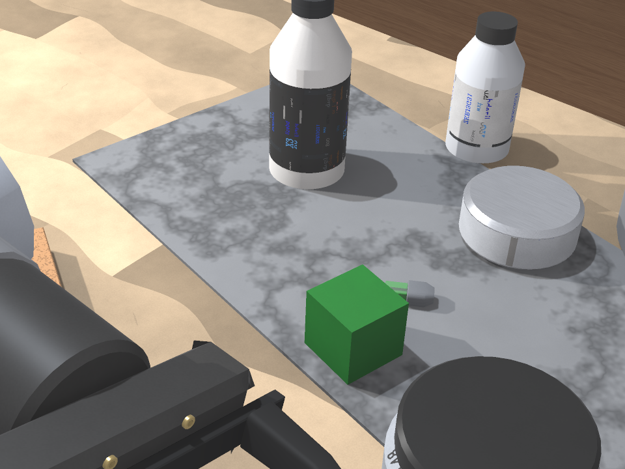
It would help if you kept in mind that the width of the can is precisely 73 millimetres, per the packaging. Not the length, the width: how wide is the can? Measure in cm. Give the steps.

Actual size = 7.3 cm (as stated)
So the width is 7.3 cm.
